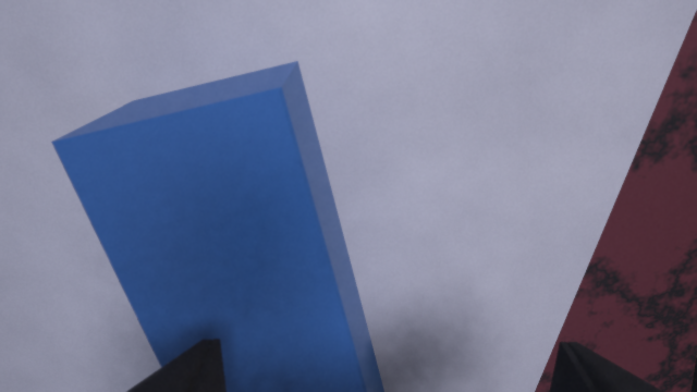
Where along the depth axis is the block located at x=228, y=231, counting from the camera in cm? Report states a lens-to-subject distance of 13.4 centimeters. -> 13.4 centimeters
